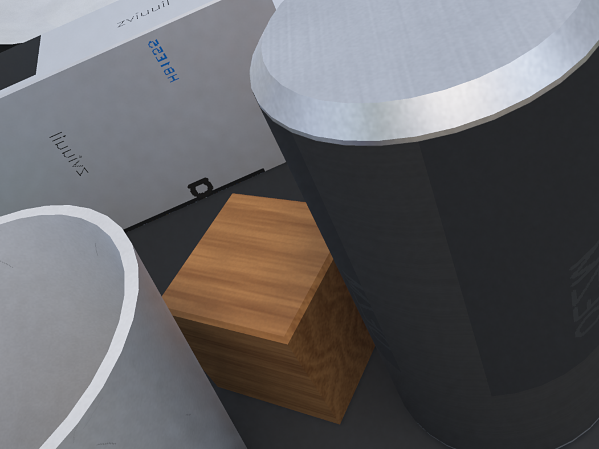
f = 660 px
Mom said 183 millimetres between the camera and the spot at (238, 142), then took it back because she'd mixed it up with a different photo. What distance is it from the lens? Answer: 286 millimetres
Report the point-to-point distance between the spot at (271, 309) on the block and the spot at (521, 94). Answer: 102 millimetres
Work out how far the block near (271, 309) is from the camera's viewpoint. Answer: 179 millimetres
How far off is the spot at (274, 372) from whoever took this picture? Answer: 191 millimetres
